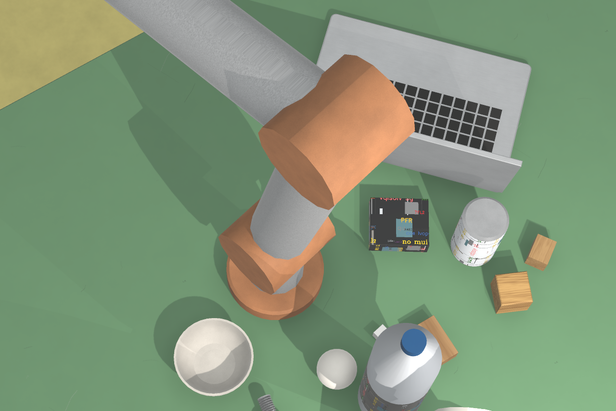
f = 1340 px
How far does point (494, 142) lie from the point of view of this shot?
Maybe 2.03 m.
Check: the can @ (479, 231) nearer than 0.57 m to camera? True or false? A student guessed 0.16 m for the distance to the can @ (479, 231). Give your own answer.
false
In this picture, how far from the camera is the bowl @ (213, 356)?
It's about 1.9 m away.
